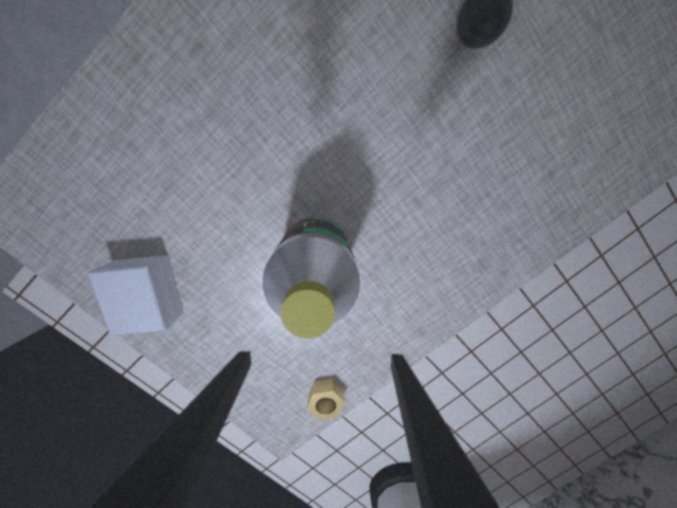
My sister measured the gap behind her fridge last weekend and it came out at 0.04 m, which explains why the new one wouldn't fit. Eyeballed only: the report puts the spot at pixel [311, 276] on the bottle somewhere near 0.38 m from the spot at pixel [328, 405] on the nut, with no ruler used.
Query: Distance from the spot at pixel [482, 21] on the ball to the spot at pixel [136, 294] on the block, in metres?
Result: 0.36 m
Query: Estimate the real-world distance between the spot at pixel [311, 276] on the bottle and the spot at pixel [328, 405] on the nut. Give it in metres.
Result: 0.238 m
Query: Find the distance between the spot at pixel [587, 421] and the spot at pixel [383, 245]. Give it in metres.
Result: 0.376 m
